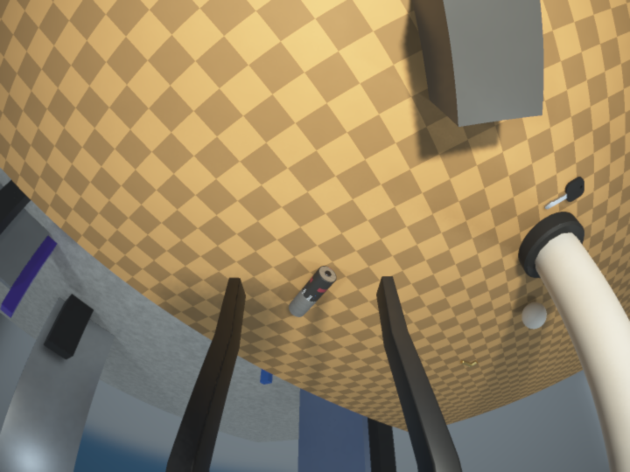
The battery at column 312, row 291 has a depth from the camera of 0.305 metres.
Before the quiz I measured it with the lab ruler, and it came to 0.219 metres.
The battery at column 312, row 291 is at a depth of 0.219 metres.
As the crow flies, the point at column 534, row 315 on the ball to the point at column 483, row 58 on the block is 0.265 metres.
